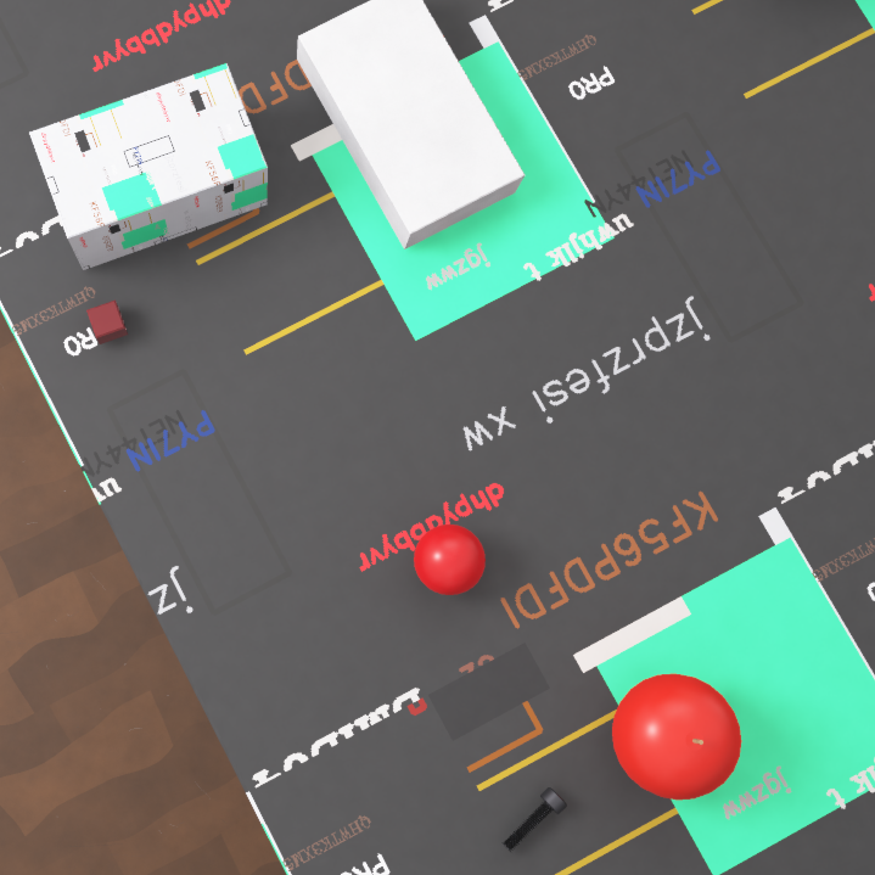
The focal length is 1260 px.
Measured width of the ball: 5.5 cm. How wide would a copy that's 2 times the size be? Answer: That would be 11 cm.
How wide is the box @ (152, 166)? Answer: 16.6 cm wide.
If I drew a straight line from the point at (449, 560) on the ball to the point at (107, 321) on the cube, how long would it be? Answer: Straight line: 34 cm.
